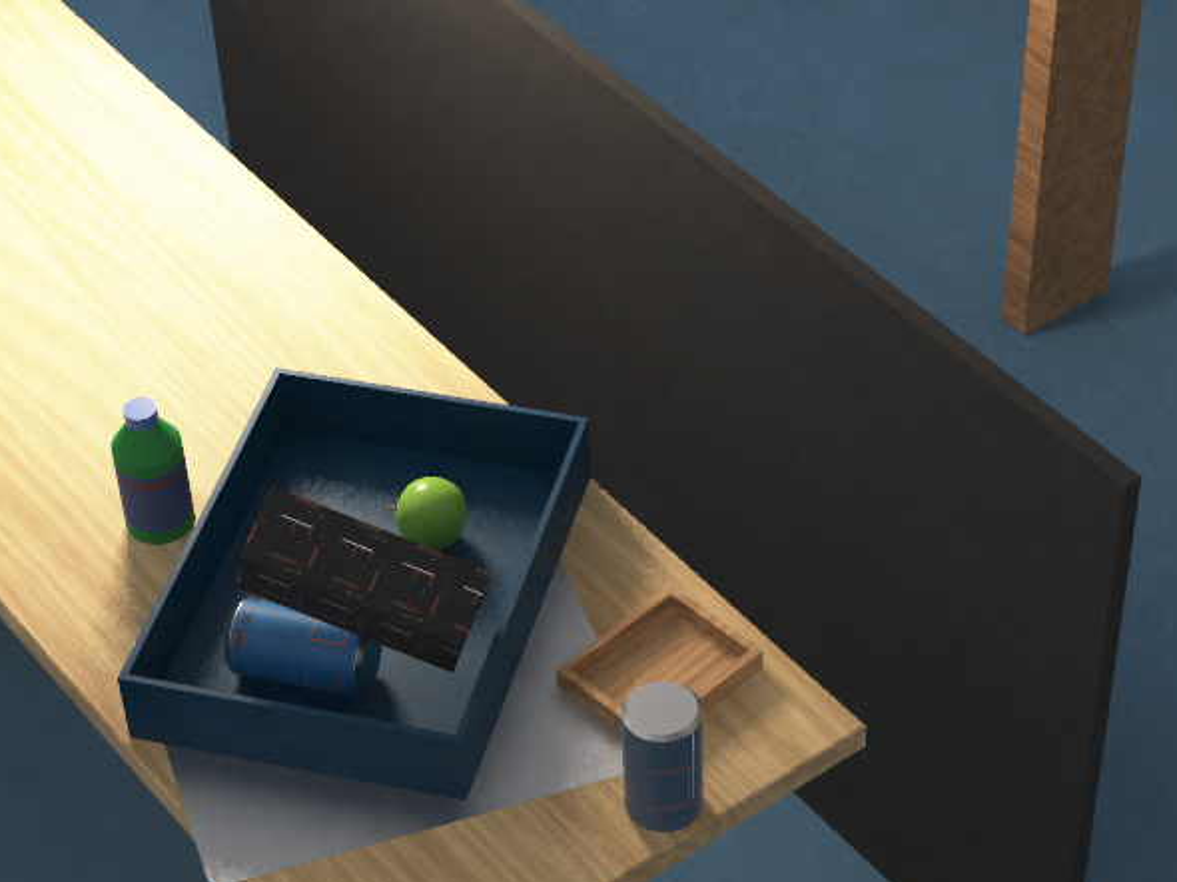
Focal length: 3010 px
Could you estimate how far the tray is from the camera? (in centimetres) 263 centimetres.
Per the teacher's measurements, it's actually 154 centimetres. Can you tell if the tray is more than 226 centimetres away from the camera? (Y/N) N.
